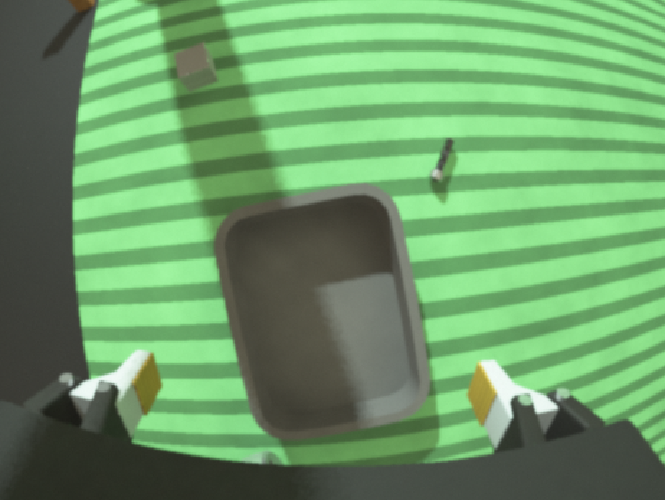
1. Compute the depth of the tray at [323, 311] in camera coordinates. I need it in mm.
214mm
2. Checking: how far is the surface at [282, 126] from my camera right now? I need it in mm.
220mm
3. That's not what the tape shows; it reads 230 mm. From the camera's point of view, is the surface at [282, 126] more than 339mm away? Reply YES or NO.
NO
